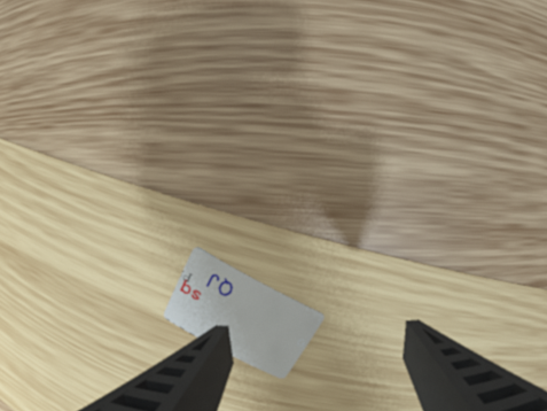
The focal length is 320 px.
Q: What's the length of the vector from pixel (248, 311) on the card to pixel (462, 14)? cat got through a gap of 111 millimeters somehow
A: 231 millimeters.
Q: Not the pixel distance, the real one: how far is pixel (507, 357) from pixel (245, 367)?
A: 187 millimeters.
